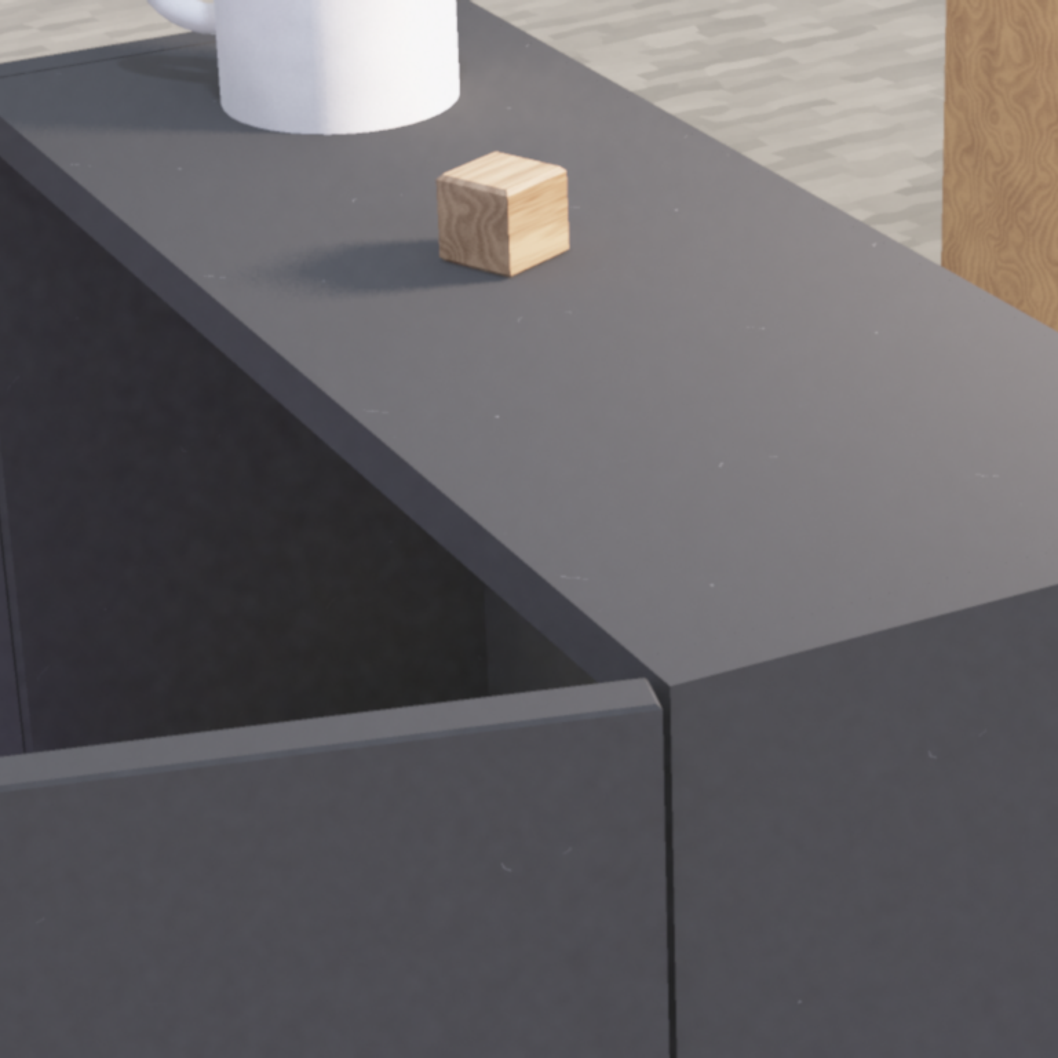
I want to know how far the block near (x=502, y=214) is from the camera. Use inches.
about 36.7 inches

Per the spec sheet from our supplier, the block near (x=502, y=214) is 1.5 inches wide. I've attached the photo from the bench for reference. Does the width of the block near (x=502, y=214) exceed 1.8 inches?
no

